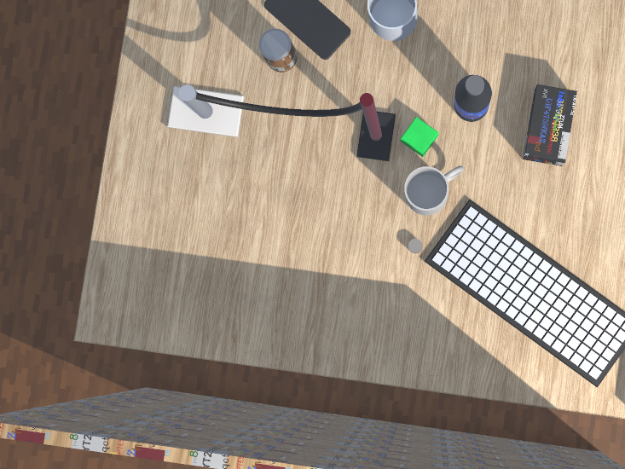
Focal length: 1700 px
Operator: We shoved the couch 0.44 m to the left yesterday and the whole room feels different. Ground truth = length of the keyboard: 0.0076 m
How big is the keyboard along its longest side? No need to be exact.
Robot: I think there's been a mix-up: it looks like 0.4 m, not 0.0076 m.
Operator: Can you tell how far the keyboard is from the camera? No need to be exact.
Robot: approx. 2.9 m
